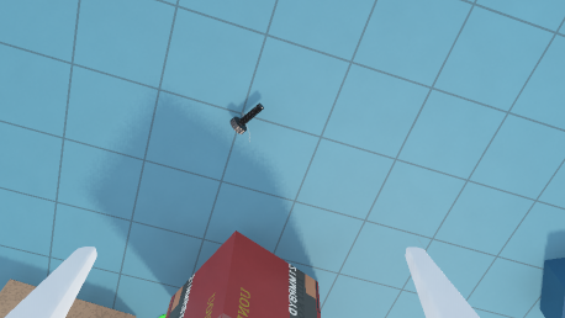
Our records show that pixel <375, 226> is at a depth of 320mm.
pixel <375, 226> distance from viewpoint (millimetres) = 320
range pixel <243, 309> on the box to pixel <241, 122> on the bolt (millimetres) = 110
